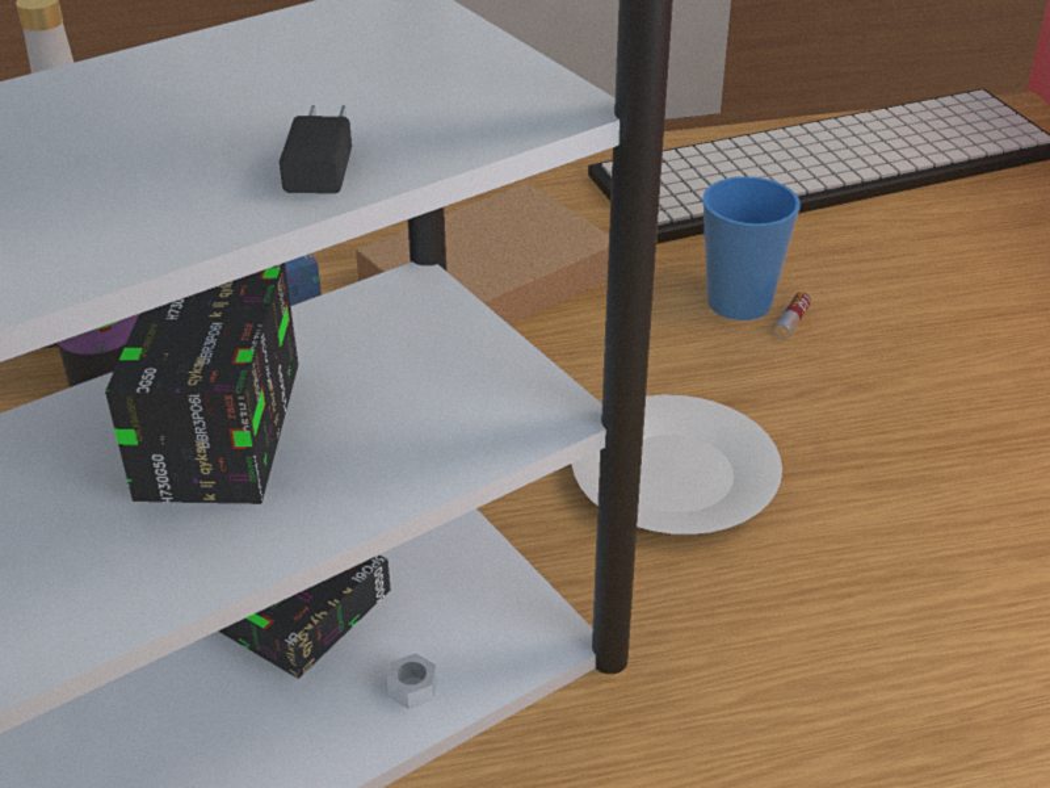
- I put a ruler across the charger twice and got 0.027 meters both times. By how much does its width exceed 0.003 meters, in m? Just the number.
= 0.024
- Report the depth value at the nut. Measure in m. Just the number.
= 0.762
